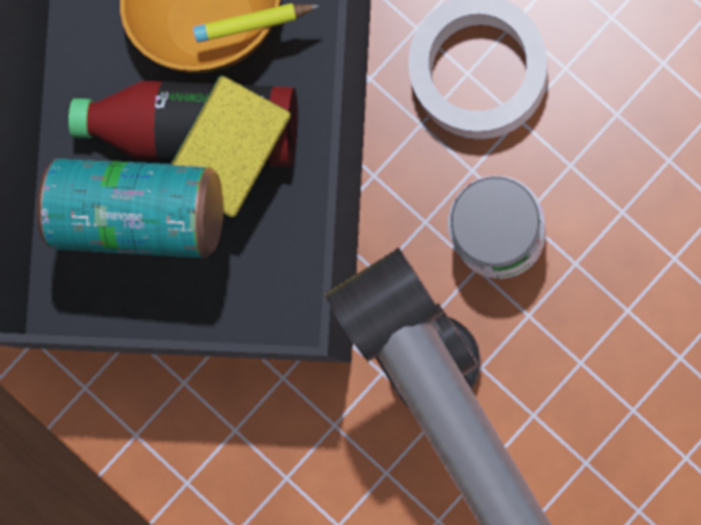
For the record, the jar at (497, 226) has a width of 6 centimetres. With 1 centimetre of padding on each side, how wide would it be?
8 centimetres
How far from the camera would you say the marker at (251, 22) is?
142 centimetres
